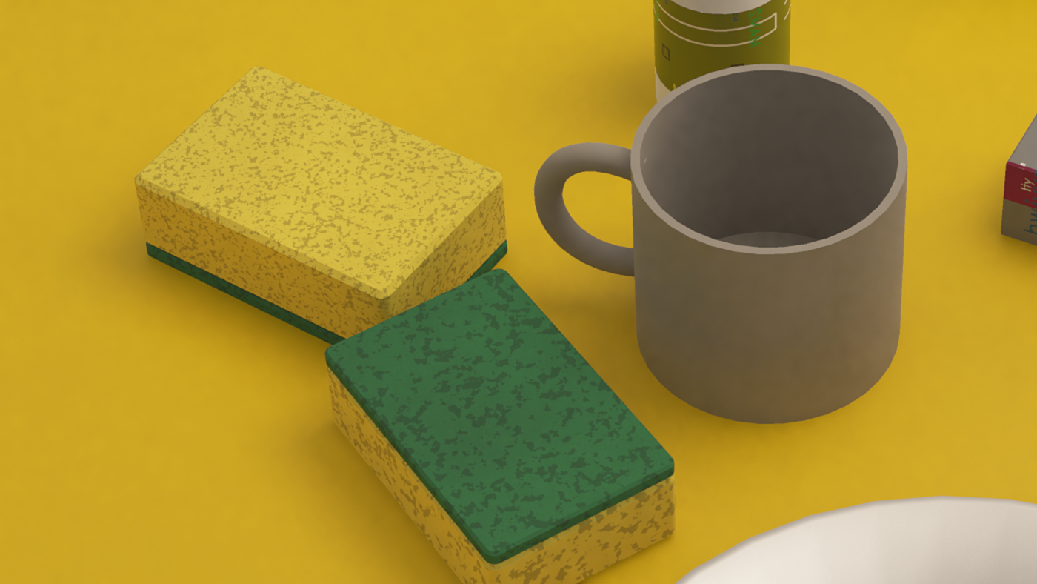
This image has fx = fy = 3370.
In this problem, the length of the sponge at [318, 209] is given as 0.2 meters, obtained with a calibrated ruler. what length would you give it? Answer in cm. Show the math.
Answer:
Physical size ≈ 20.0 cm (your figure)
No estimate is needed, so the answer is 20.0 cm.
